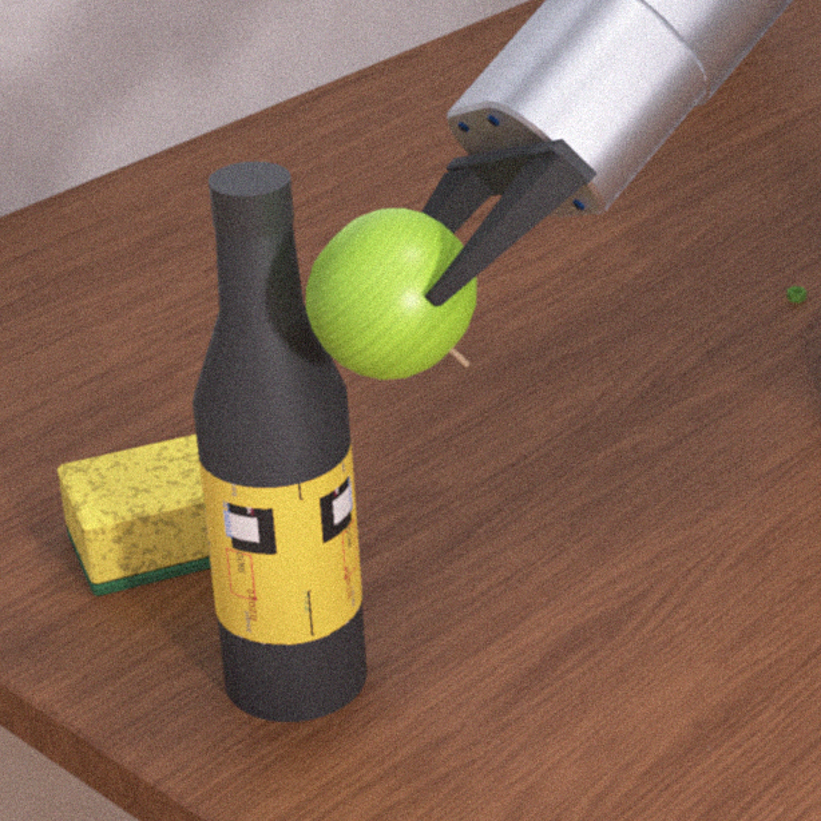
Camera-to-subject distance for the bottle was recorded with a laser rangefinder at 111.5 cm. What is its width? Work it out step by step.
Distance from the camera = 111.5 cm (your figure)
Endpoints: (198, 447), (349, 435)
Apparent size = sqrt((349 - 198)^2 + (447 - 435)^2) = 151 px
Focal length ≈ 2110 px
Actual size = distance from the camera * apparent size / focal length = 111.5 * 151 / 2110 = 8.0 cm
